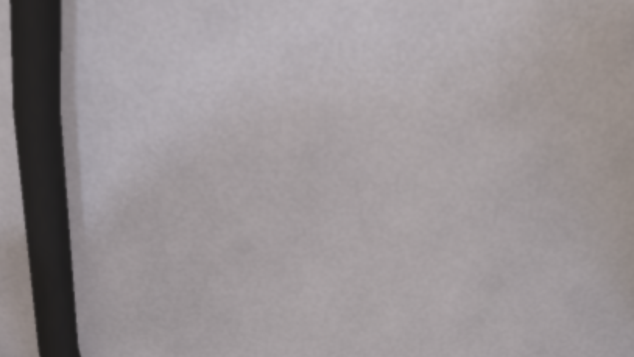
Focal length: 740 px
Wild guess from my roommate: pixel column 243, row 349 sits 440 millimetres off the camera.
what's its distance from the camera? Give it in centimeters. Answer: 12.2 cm.
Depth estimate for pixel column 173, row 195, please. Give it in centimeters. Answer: 11 cm.
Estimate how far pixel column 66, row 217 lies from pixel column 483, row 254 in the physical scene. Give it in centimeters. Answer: 6.2 cm.
